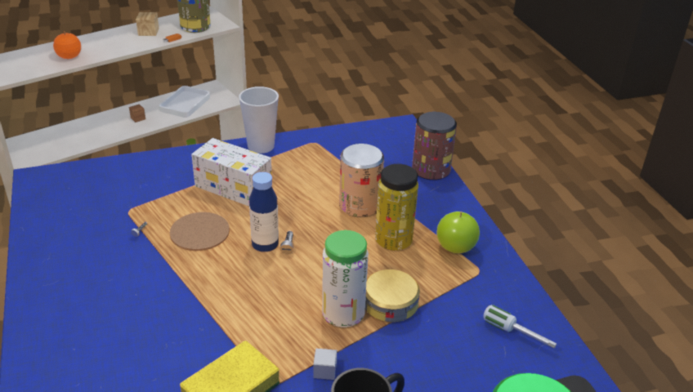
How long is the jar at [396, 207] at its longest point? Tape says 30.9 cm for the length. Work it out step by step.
Actual span: about 30.9 cm (as stated)
There's nothing to calculate: the length is 30.9 cm.
